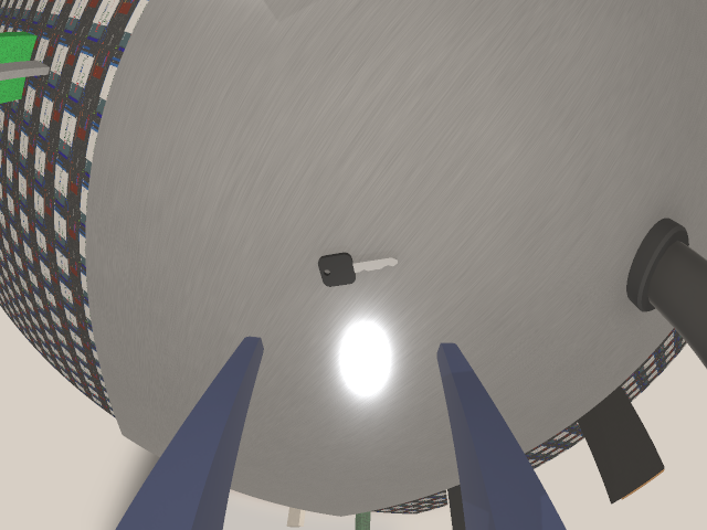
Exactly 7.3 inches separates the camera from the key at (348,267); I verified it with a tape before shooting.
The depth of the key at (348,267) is 7.3 inches.
